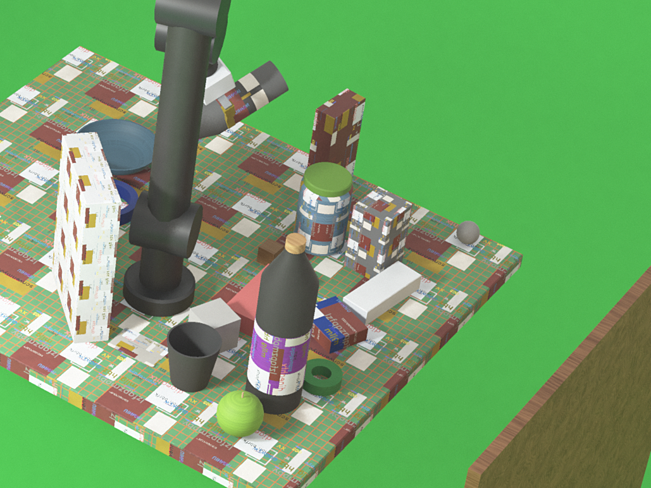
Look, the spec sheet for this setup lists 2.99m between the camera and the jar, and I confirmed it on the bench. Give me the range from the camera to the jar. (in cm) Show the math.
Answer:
Depth: about 299.0 cm (as stated)
So the depth is 299.0 cm.
